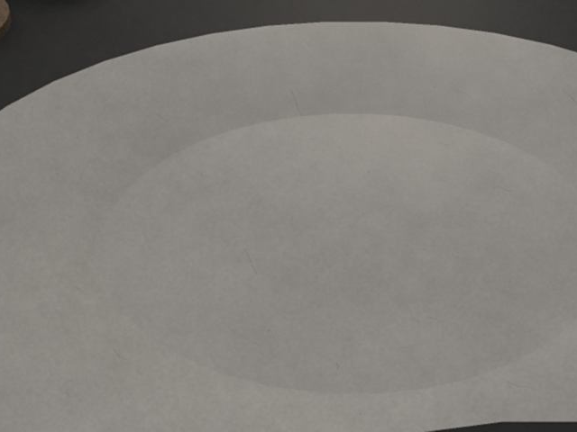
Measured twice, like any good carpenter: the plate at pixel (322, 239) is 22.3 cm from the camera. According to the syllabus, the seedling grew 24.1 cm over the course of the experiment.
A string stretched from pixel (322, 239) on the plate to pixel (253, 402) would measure 5.4 cm.
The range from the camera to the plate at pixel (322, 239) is 22.3 cm.
